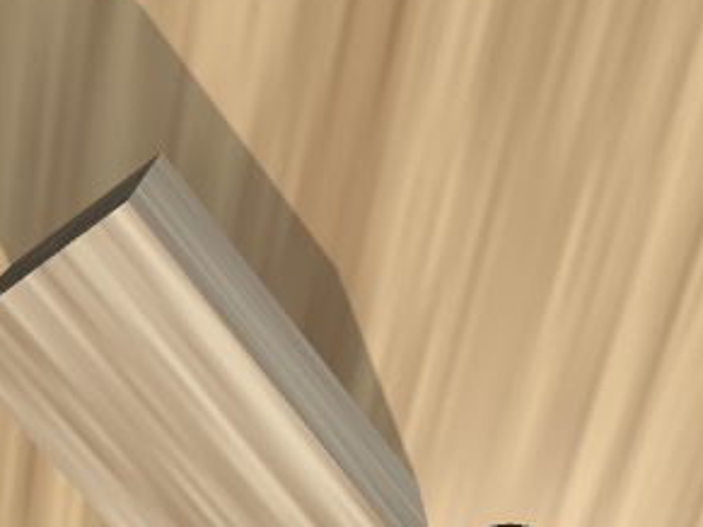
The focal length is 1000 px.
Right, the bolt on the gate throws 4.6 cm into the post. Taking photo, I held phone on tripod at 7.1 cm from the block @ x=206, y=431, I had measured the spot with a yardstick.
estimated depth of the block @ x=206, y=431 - 7.1 cm
